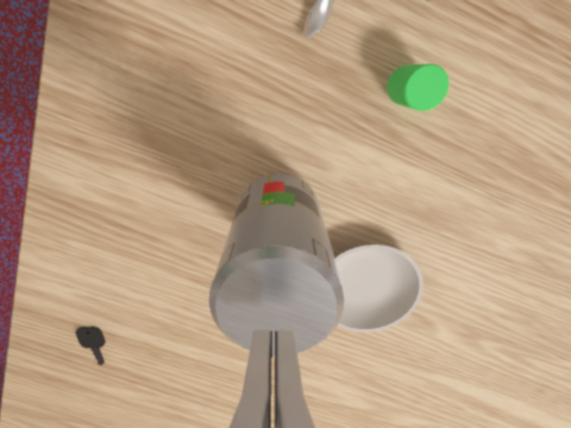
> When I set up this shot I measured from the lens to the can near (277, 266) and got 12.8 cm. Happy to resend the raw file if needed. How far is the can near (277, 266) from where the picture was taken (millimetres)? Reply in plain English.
It's 128 mm.
